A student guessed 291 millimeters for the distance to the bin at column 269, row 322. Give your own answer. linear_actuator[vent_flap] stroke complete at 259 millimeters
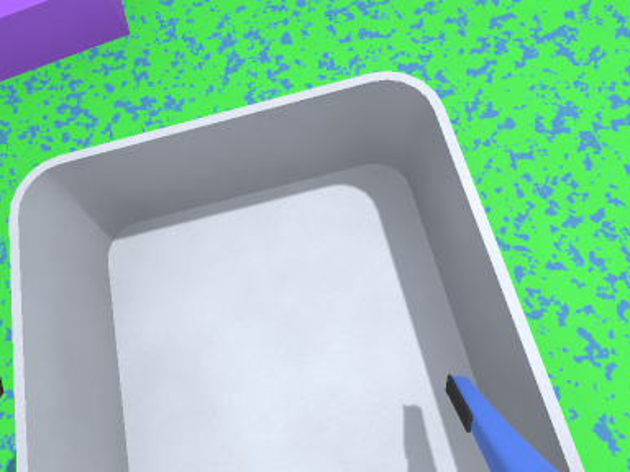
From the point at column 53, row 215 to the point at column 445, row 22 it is 159 millimeters.
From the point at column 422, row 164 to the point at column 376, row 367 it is 64 millimeters.
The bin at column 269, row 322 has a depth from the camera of 167 millimeters.
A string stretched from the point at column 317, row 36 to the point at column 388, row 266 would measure 97 millimeters.
